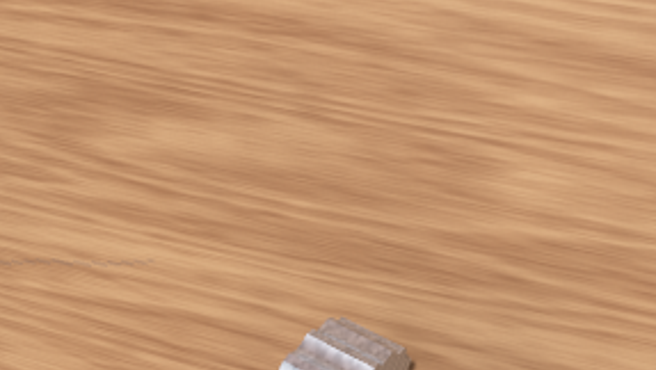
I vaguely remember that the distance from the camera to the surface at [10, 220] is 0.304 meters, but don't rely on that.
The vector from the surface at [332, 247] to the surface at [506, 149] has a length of 0.038 meters.
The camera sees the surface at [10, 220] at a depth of 0.22 meters.
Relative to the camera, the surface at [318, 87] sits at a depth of 0.186 meters.
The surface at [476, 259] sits 0.176 meters from the camera.
